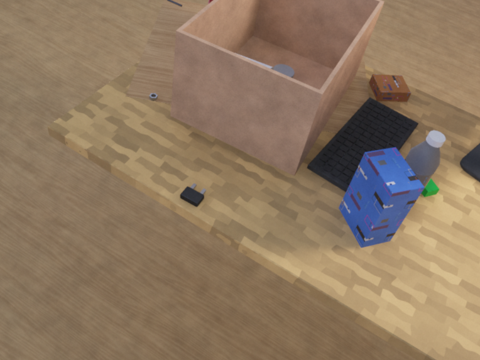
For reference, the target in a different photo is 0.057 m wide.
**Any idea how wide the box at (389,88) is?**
0.091 m

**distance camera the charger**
0.95 m

